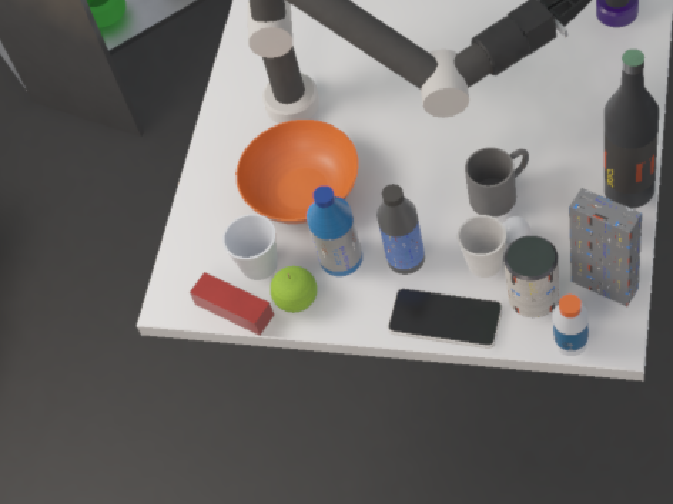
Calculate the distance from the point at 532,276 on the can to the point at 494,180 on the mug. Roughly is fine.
Estimated: 1 ft.
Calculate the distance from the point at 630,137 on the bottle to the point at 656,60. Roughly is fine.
That's roughly 1 ft.
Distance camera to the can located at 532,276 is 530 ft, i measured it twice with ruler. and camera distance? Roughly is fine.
Roughly 6 ft. The 530 ft figure must have the wrong number or unit.
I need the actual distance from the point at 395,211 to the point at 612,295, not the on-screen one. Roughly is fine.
Around 1 ft, point to point.
